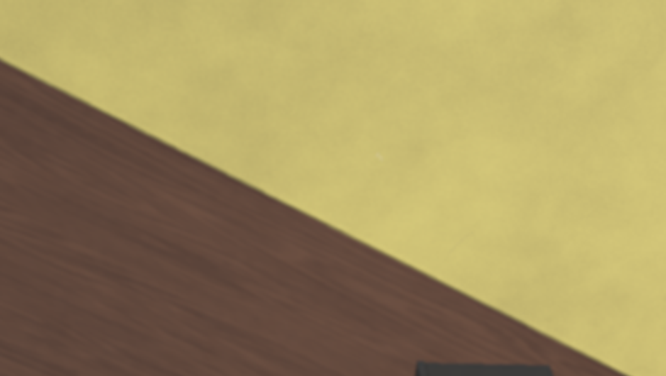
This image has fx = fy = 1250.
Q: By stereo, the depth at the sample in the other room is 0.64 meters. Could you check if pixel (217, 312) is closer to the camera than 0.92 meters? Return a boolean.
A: False
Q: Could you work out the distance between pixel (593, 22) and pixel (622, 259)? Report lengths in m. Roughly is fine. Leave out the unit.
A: 0.1
